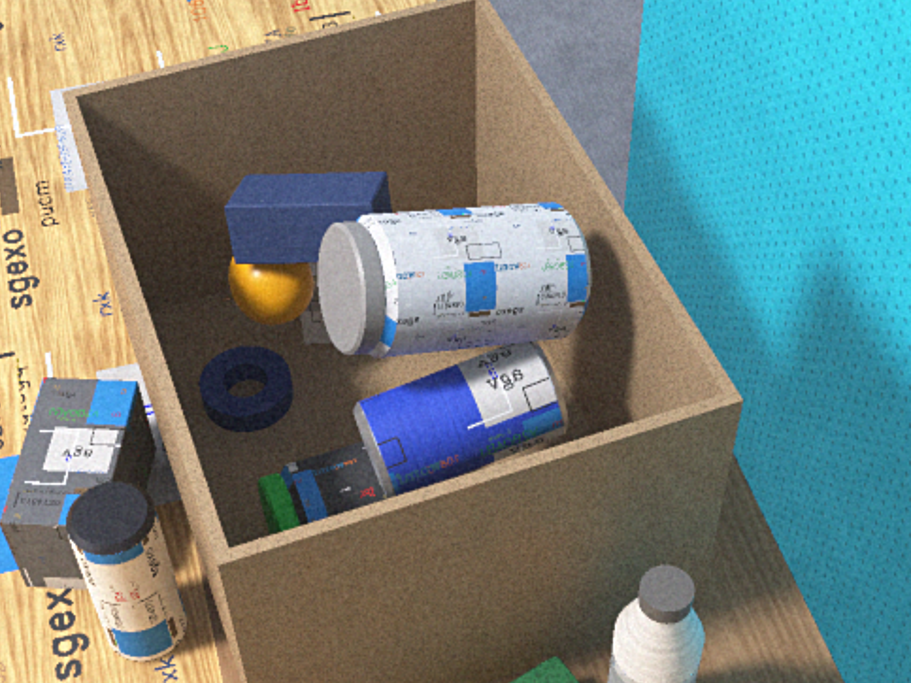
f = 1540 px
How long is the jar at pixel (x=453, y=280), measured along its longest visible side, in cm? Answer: roughly 16.1 cm
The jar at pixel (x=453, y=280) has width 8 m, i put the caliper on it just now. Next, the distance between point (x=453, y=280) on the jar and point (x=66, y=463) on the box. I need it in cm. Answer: roughly 30.4 cm
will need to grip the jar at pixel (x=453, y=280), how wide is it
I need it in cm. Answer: 8 m can't be right. It looks like about 8 cm.
